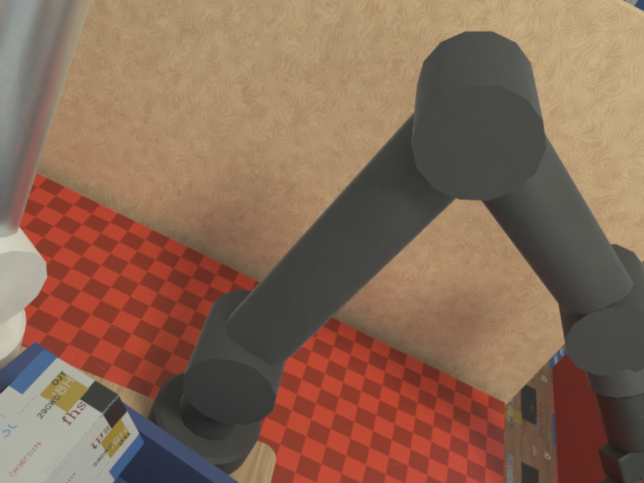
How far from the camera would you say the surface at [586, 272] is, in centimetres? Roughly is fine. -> about 55cm
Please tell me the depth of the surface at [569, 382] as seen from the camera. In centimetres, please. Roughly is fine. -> about 244cm
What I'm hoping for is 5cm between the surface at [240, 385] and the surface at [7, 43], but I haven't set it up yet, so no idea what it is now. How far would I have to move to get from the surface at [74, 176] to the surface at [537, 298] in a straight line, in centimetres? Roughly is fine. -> about 57cm
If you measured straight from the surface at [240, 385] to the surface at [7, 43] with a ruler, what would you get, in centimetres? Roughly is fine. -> about 30cm
